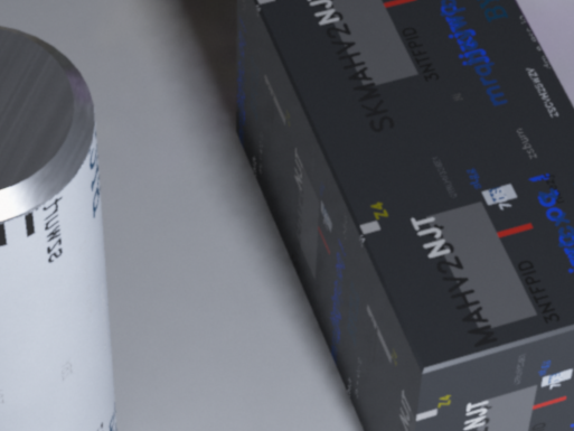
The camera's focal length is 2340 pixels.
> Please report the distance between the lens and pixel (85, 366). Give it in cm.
Approximately 52.8 cm
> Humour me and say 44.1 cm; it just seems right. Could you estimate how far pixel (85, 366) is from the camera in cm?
Approximately 52.8 cm
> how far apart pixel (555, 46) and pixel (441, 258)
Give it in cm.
Approximately 14.8 cm
